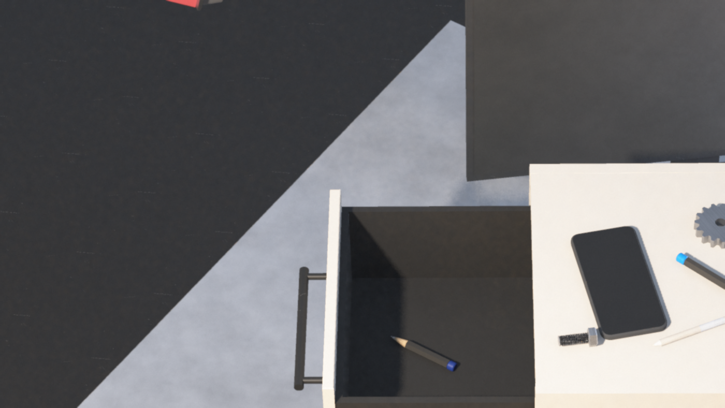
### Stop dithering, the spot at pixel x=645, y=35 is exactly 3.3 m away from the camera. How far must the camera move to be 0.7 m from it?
That would be 2.6 m.

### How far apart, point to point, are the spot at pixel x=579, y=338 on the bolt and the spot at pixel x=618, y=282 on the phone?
It comes to 0.09 m.

